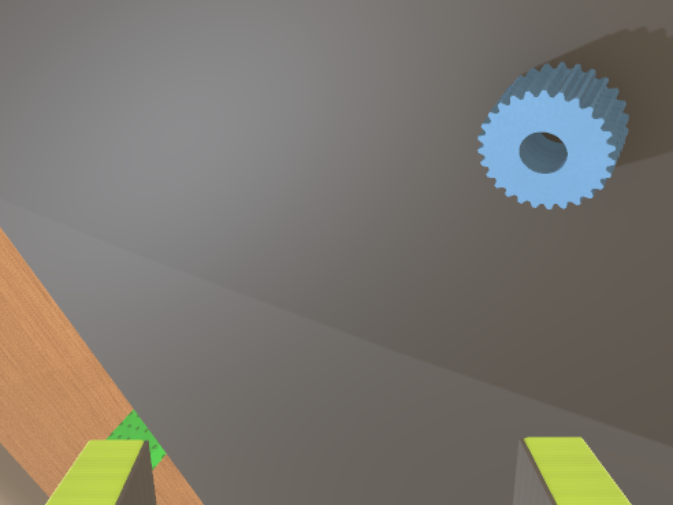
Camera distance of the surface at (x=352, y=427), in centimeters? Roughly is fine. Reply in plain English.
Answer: About 27 cm.
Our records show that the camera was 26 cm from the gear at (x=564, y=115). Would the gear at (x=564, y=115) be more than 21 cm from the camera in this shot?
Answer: Yes
